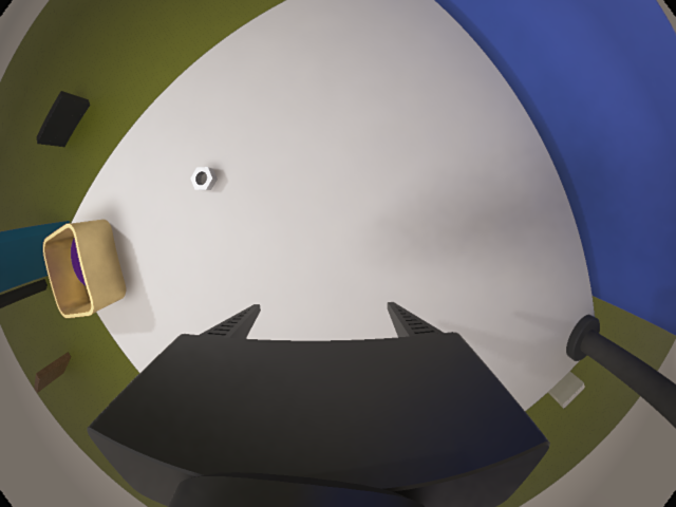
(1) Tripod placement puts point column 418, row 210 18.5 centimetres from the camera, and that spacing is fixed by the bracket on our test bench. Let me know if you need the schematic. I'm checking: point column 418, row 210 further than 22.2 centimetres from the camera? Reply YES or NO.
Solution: NO
